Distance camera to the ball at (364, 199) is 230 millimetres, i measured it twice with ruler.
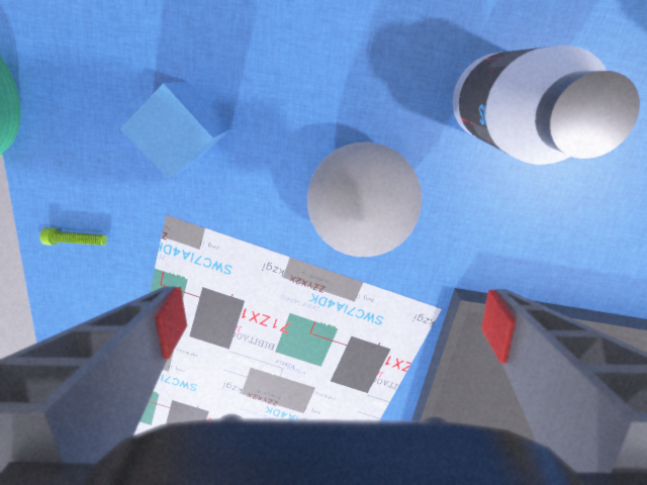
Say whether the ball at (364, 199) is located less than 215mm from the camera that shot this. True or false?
False.
